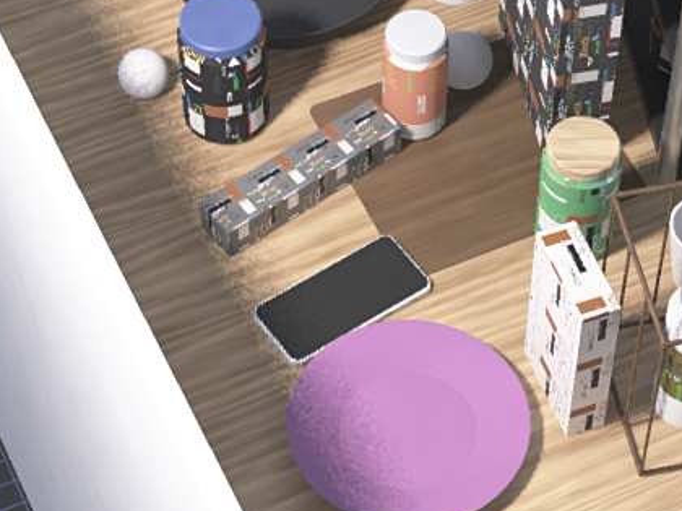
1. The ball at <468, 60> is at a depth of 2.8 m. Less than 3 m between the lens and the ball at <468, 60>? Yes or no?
yes
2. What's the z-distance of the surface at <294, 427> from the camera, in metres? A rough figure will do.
2.6 m
